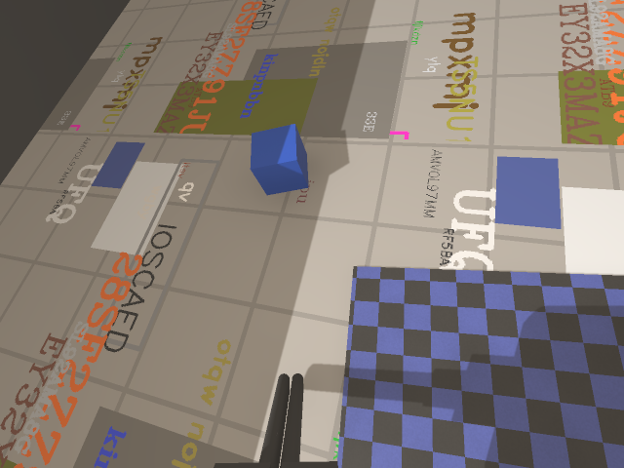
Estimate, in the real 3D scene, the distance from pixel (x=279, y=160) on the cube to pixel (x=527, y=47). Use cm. 17.8 cm.
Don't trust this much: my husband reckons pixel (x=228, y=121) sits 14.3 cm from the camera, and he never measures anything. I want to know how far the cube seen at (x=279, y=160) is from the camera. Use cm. 19.7 cm.
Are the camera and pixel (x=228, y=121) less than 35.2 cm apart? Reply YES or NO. YES.
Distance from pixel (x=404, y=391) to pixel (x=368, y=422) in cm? 2 cm.
